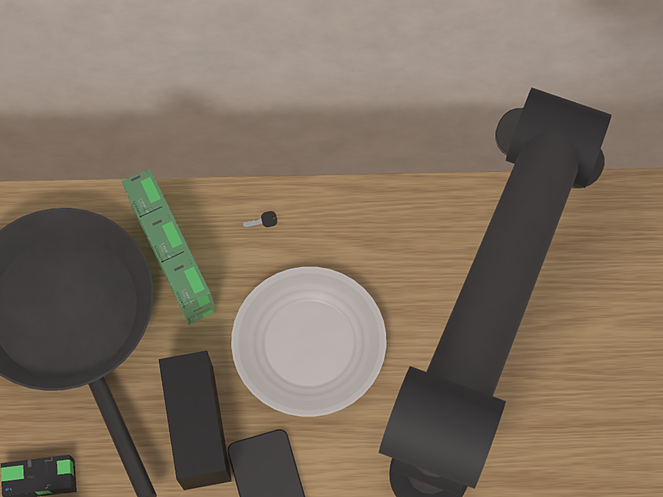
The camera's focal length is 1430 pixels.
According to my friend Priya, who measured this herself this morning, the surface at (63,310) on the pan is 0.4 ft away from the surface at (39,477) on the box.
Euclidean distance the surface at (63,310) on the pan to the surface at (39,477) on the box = 0.4 ft
